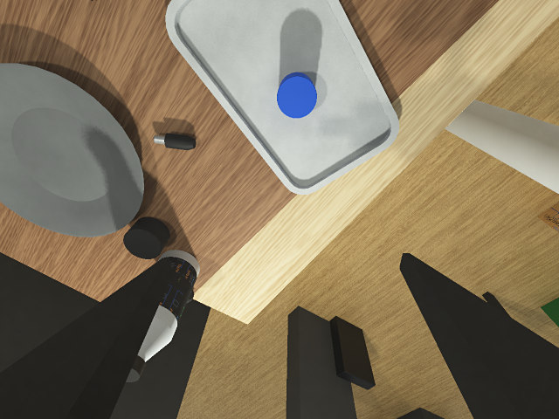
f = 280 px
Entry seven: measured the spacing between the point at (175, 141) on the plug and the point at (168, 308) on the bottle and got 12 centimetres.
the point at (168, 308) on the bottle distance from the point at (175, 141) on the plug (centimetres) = 12
